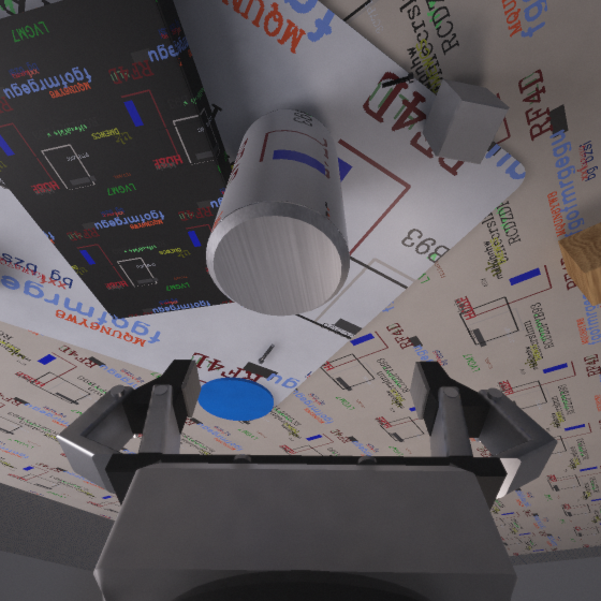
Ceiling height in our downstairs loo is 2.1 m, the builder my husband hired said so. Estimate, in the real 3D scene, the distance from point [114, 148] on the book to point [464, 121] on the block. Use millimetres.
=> 205
